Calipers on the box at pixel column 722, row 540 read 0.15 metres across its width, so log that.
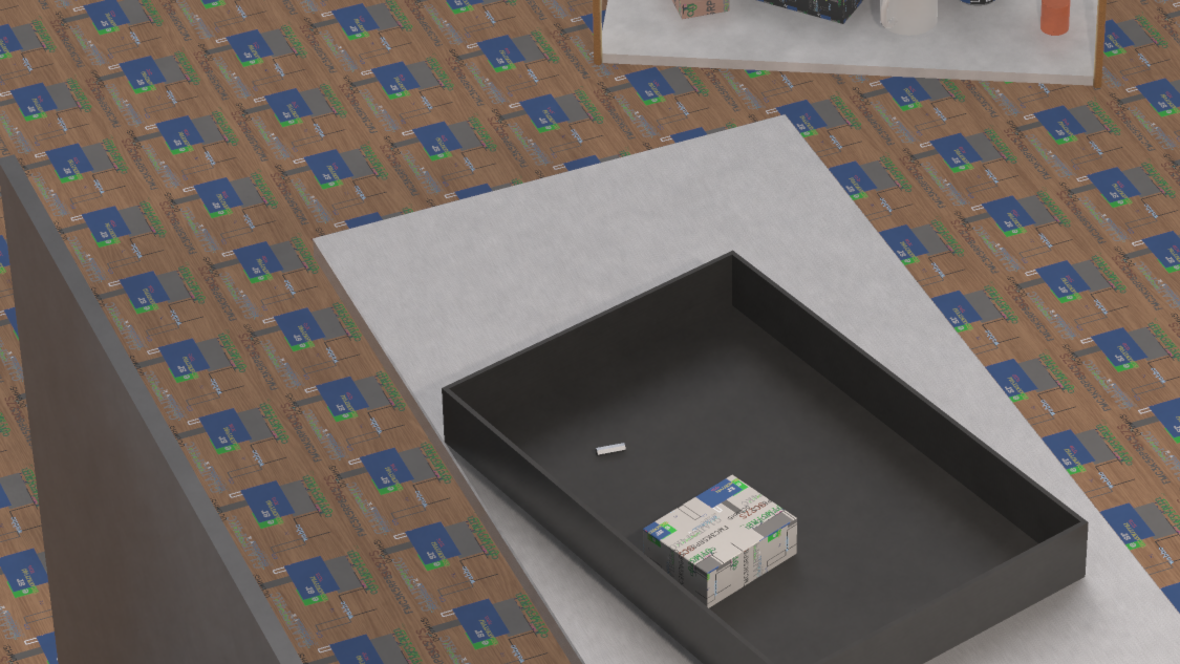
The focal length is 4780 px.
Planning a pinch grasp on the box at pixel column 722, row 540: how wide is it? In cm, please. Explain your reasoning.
Physical size ~ 15.0 cm (from the question)
There's nothing to calculate: the width is 15.0 cm.
